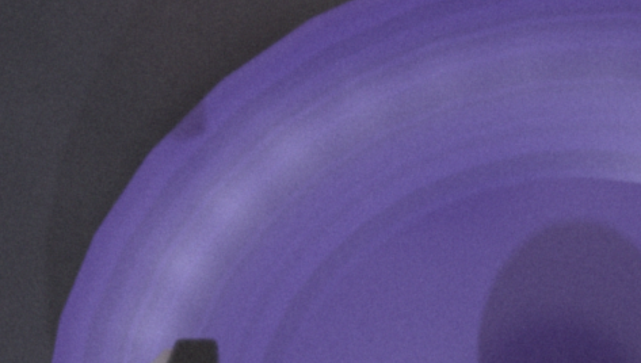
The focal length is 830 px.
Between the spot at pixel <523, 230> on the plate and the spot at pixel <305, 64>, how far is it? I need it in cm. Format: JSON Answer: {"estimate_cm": 5.7}
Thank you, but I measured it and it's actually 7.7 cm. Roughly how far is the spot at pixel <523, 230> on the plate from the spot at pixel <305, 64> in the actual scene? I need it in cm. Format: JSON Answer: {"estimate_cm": 7.7}
